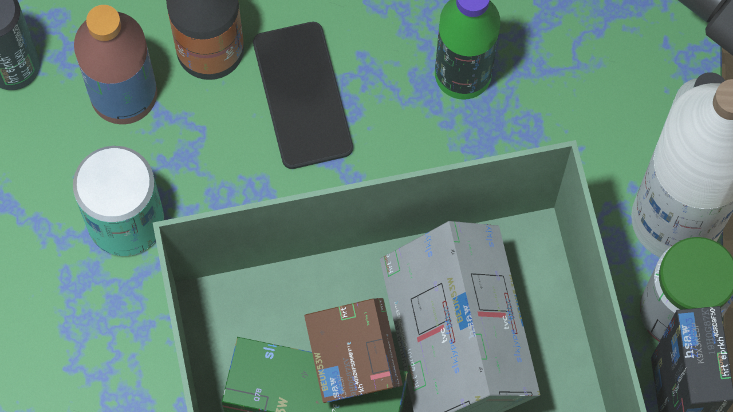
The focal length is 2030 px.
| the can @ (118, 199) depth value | 1.84 m |
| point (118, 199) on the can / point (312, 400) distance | 0.25 m |
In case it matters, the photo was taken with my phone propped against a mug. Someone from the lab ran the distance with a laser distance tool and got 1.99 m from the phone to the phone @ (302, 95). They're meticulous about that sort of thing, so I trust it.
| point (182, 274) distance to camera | 1.92 m |
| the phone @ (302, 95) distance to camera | 1.99 m |
